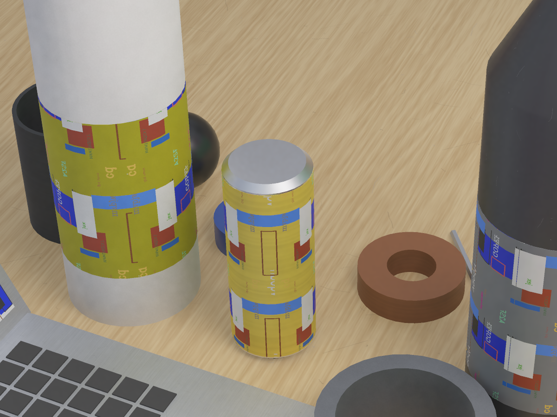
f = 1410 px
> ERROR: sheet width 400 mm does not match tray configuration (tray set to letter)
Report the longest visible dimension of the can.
139 mm
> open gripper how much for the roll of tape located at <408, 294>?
69 mm
